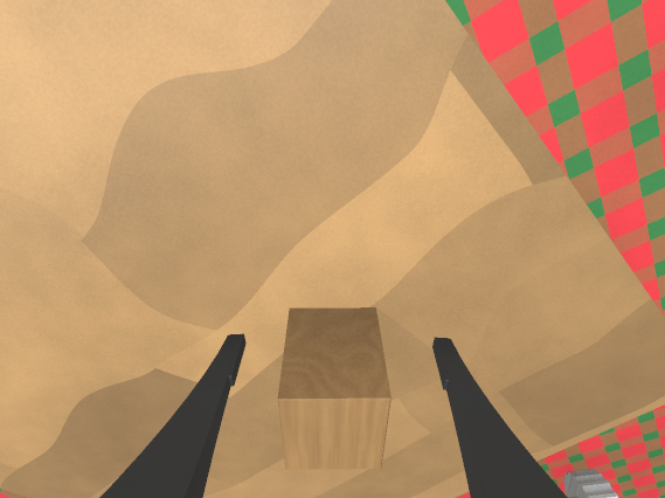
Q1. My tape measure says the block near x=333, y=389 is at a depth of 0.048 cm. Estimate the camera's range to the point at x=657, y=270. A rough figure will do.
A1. Roughly 14 cm

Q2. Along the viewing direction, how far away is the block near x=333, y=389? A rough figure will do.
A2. About 11 cm, going by the photo. Is 0.048 cm a typo?

